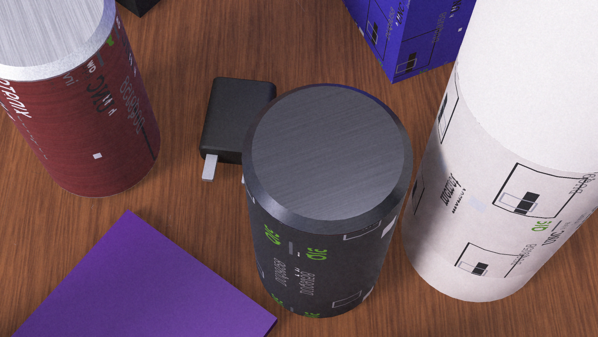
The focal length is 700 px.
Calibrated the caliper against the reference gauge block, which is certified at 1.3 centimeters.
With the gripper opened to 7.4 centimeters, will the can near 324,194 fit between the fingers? Yep
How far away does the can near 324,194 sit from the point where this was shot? The camera is 25.9 centimeters from the can near 324,194.
